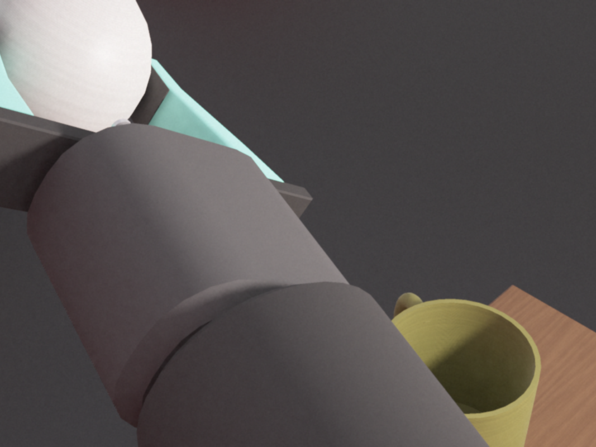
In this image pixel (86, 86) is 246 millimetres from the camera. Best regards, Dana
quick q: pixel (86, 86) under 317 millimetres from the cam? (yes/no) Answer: yes
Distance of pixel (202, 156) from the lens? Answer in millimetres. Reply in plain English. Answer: It's 213 millimetres away.
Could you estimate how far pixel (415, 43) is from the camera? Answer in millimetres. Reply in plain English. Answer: The depth is 1981 millimetres.
